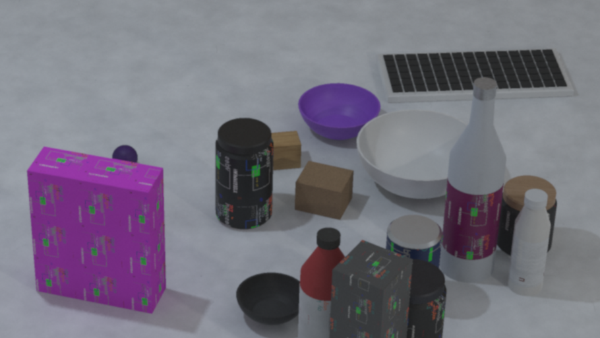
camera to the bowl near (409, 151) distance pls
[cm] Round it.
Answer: 268
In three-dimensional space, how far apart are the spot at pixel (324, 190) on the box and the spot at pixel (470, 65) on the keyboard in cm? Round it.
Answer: 47
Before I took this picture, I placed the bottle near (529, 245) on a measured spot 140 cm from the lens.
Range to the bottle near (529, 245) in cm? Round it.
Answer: 140
